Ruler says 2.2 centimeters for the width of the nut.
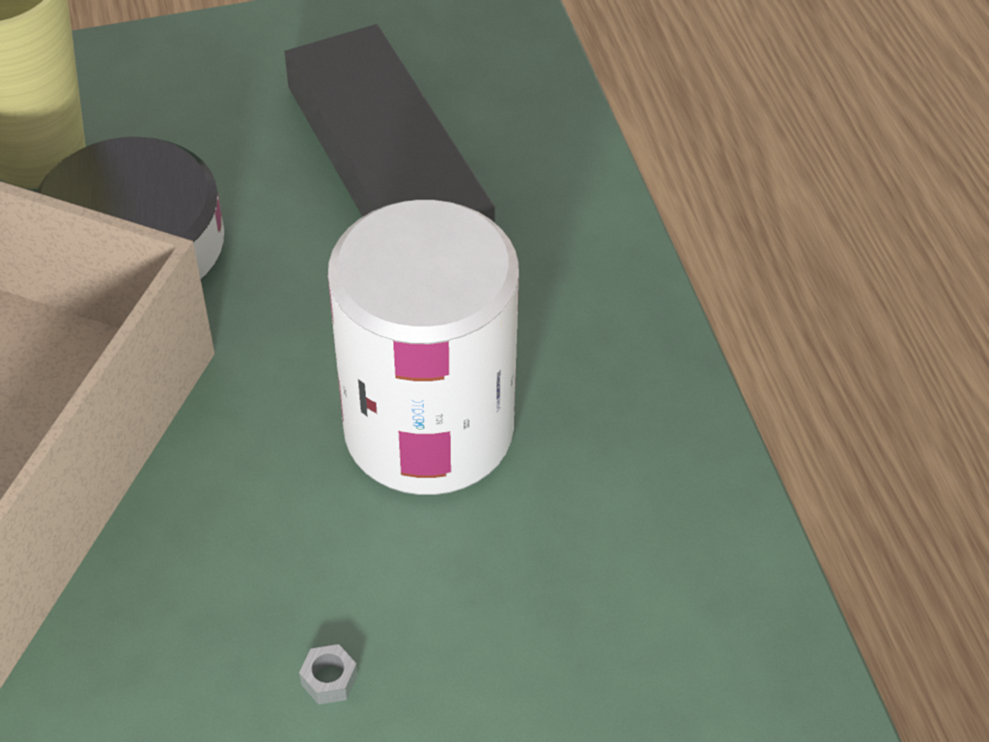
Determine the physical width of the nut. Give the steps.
Actual span ≈ 2.2 cm (given)
So the width is 2.2 cm.
